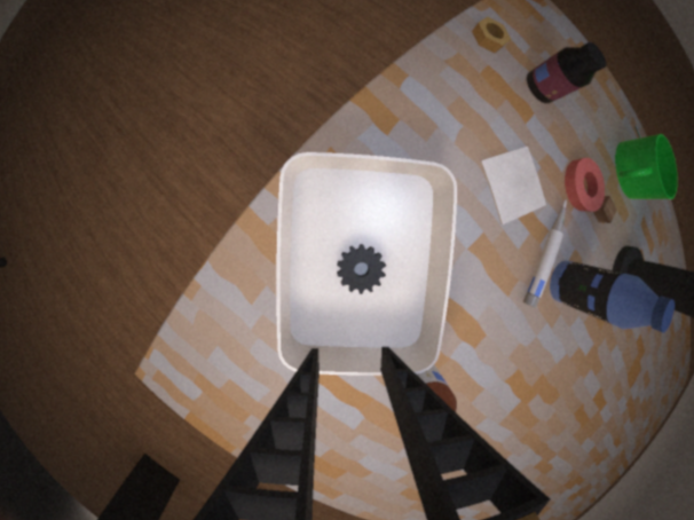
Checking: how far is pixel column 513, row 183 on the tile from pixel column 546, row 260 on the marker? Approximately 9.2 cm.
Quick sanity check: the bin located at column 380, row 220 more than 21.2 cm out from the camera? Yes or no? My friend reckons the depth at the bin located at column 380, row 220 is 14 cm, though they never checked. Yes.
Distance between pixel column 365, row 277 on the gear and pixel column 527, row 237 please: Approximately 18.8 cm.
